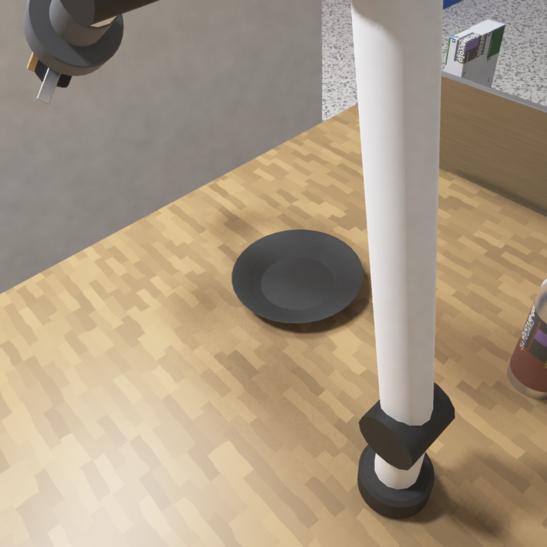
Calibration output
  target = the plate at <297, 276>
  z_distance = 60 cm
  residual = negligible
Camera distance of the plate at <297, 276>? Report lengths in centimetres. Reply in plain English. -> The z-distance from the camera to the plate at <297, 276> is 60 cm.
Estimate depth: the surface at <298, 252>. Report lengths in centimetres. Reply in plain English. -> The camera sees the surface at <298, 252> at a depth of 62.4 cm.
